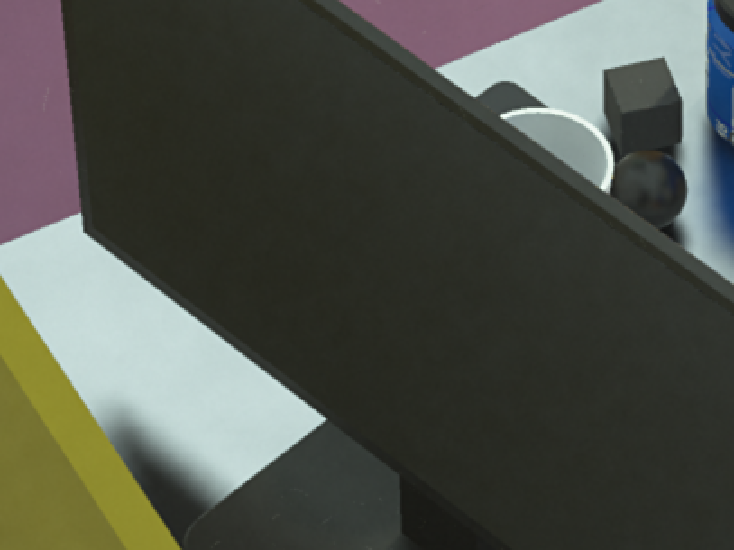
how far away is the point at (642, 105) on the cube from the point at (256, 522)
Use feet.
1.1 feet
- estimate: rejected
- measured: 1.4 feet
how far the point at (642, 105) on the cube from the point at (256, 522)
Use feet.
1.4 feet
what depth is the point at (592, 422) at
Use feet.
11.4 feet
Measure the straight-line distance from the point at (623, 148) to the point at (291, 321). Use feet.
1.3 feet
